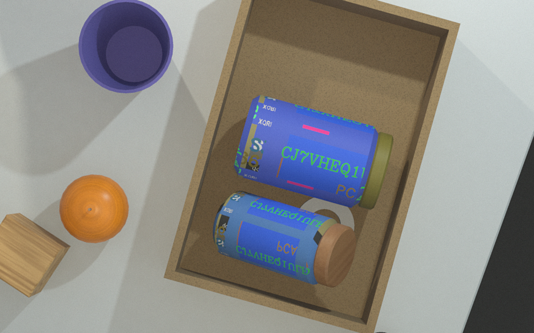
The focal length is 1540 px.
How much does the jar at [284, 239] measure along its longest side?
~0.13 m
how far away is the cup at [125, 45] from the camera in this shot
~1.49 m
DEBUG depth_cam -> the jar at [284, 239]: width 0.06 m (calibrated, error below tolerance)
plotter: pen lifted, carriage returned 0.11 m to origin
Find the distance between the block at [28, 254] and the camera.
~1.36 m
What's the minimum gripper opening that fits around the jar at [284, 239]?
0.06 m
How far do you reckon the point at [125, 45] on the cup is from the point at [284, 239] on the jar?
~0.25 m
